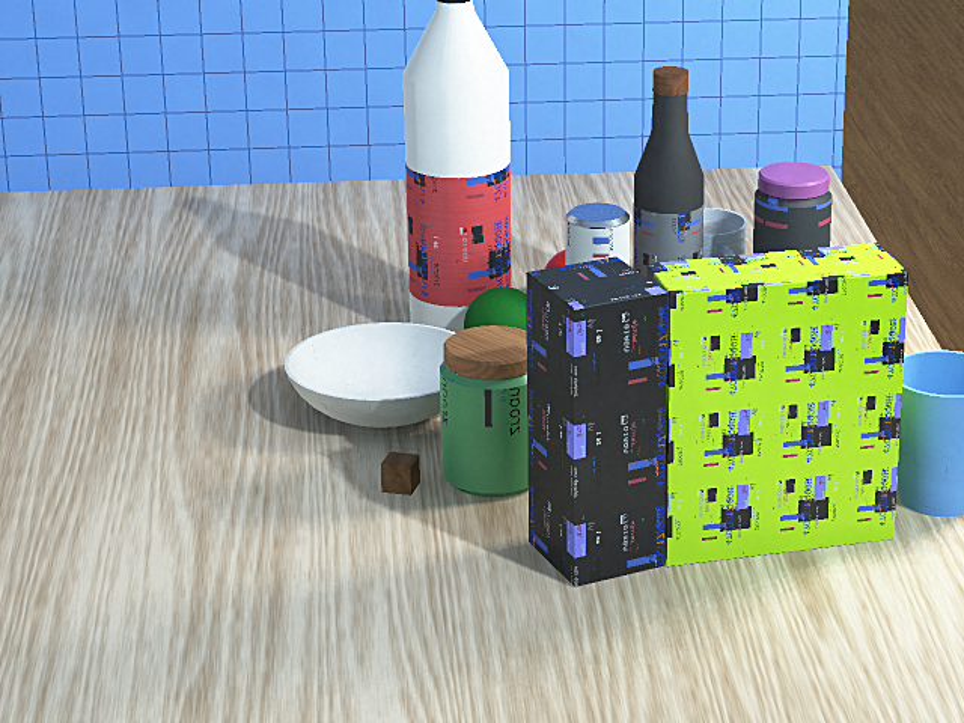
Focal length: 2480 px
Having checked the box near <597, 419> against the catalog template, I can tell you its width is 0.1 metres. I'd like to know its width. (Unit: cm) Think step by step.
Physical span = 10.0 cm (as stated)
No estimate is needed, so the answer is 10.0 cm.
